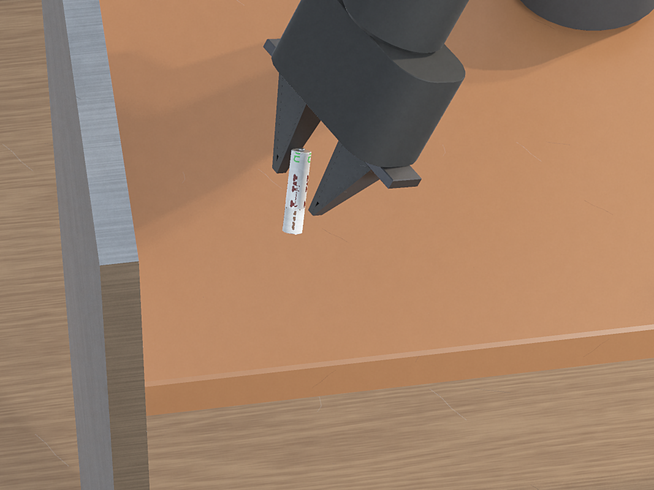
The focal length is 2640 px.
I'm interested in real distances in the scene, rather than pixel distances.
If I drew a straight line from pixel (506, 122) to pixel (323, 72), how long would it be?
0.26 m
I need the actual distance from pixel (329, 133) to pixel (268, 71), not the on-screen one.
0.06 m
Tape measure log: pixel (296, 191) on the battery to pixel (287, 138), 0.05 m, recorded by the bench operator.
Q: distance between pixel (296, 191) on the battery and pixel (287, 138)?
0.05 m
